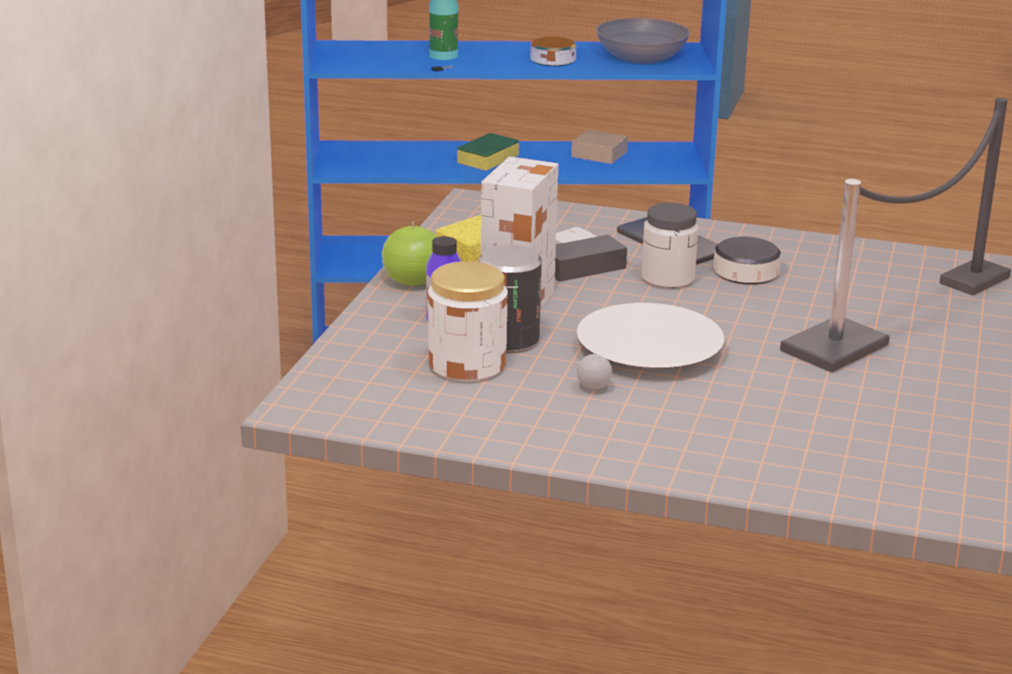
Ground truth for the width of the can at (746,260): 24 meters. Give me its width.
24 meters can't be right. It looks like about 0.08 meters.
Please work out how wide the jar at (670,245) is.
~0.07 meters
